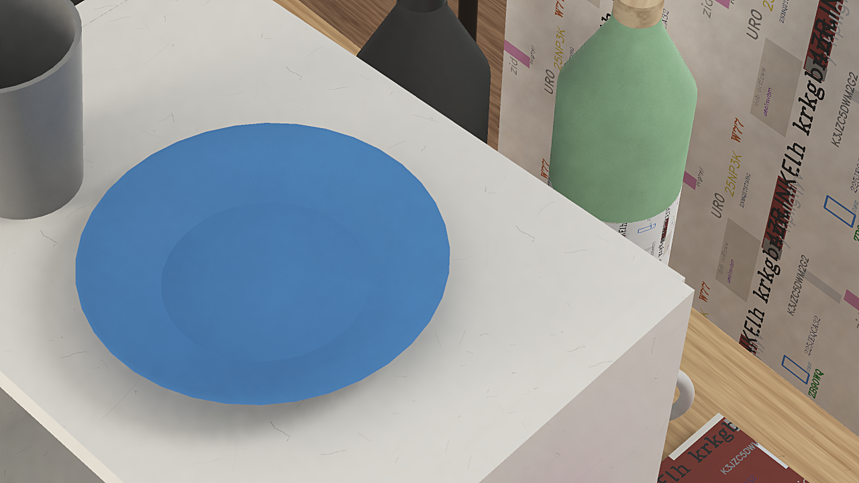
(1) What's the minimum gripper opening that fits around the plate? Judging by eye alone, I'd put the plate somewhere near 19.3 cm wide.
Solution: 18.5 cm
